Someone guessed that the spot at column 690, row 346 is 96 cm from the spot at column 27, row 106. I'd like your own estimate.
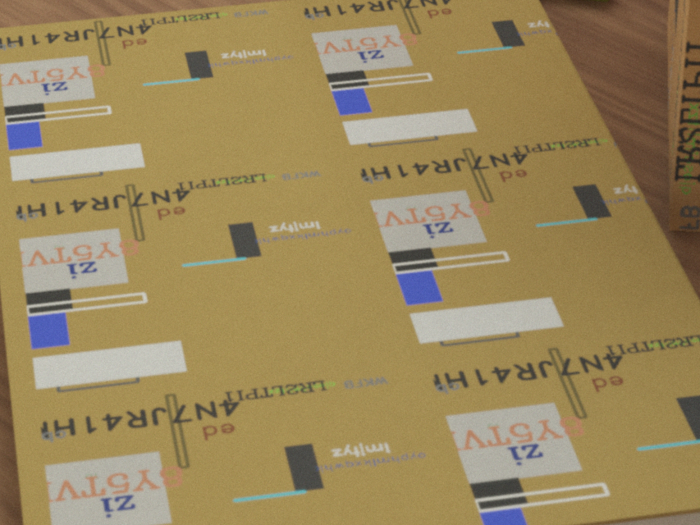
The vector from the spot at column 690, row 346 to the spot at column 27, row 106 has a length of 17 cm.
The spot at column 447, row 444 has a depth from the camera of 42 cm.
